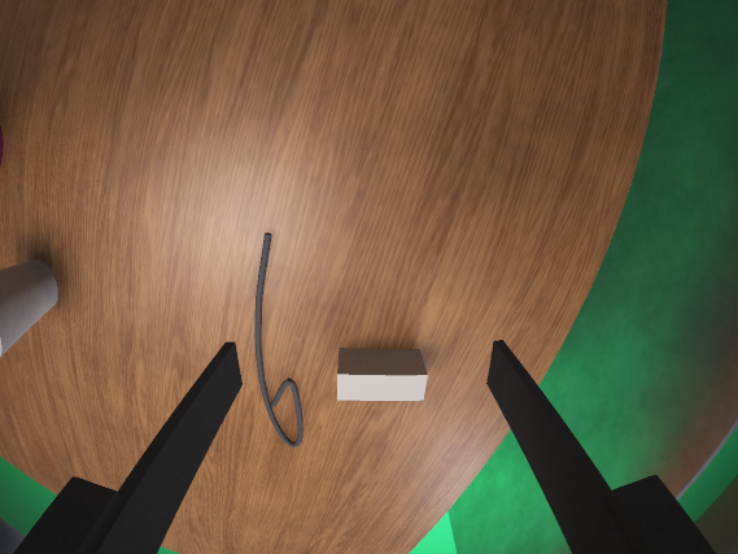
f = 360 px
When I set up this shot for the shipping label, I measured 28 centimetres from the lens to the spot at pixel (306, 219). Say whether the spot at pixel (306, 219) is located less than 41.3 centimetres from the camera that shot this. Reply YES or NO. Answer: YES.
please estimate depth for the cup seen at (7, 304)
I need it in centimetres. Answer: Depth: 20.9 centimetres.
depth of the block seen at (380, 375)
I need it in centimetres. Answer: The camera is 28.4 centimetres from the block seen at (380, 375).
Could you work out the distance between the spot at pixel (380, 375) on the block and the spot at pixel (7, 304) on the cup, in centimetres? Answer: I get 35.6 centimetres.
